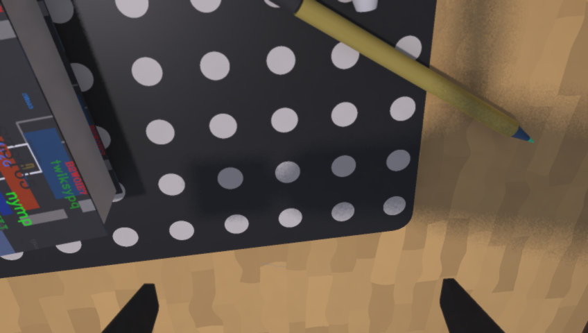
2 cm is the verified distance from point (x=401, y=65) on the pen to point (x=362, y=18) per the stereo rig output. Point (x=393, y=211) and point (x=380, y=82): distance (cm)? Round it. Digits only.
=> 6
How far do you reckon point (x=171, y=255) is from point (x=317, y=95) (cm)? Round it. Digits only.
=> 9
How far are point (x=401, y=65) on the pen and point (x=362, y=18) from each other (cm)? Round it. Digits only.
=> 2
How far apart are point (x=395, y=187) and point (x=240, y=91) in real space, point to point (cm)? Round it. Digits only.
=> 7
